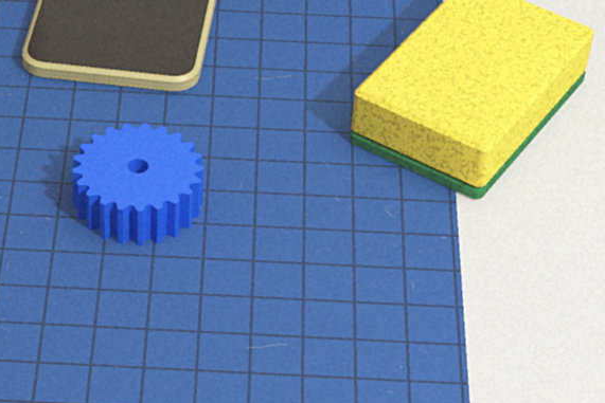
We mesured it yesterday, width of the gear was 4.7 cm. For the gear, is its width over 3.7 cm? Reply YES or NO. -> YES.
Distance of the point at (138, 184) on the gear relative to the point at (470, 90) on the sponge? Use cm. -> 13.3
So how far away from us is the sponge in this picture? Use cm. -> 74.8
